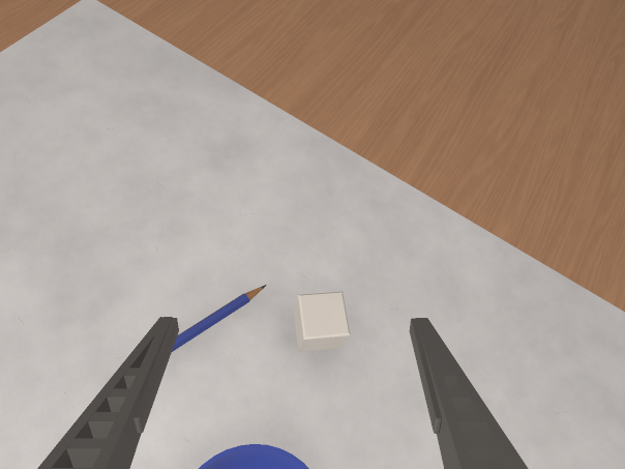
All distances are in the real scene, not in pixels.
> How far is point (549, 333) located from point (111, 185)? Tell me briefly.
roughly 42.1 centimeters
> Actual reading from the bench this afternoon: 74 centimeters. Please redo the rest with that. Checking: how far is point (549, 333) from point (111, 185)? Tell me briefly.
Straight line: 74 centimeters.
